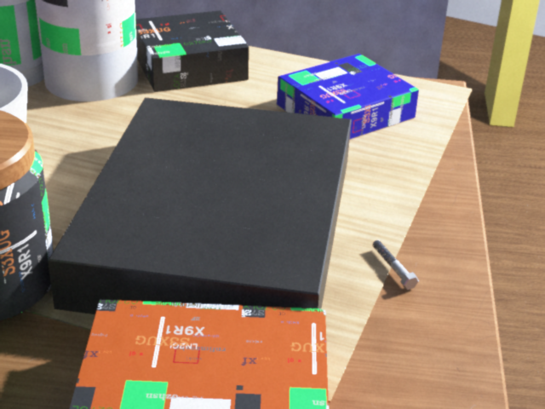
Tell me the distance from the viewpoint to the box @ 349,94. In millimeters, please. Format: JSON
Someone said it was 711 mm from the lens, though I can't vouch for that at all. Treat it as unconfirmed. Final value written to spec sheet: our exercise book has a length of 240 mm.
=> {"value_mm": 708}
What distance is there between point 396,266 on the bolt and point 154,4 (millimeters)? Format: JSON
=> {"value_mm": 711}
